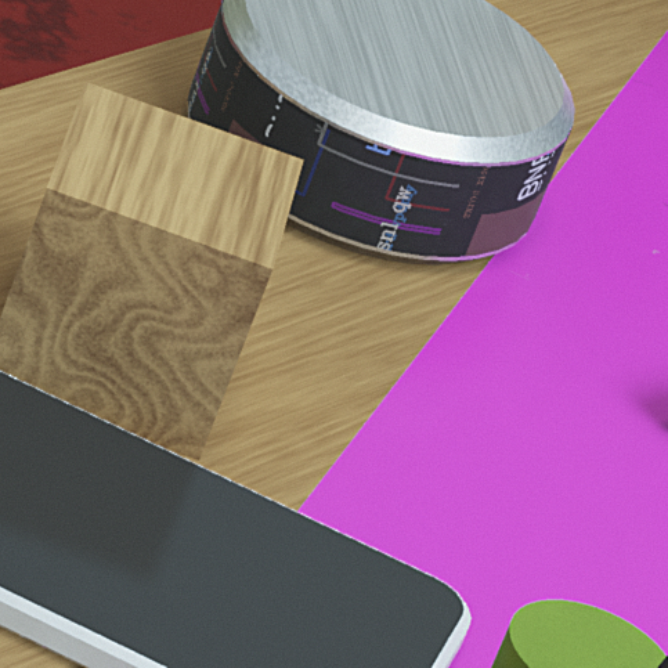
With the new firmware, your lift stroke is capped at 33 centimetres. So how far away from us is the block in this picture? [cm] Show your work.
Real size ≈ 4.9 cm
Opposite edges: (32, 230), (256, 312)
Size in pixels = √((256 − 32)² + (312 − 230)²) = 239 px
Focal length ≈ 5550 px
Distance = focal length × real size ÷ size in pixels = 5550 × 4.9 ÷ 239 = 113.8 cm
